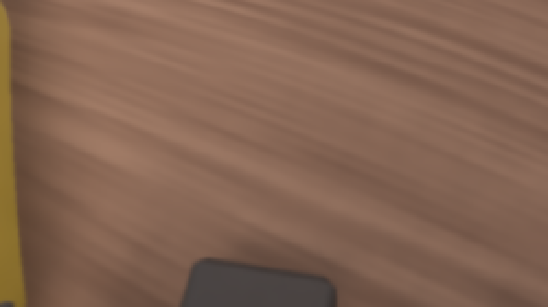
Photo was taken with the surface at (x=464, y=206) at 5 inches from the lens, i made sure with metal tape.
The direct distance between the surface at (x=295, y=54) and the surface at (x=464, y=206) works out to 2.5 inches.
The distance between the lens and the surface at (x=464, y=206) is 5 inches.
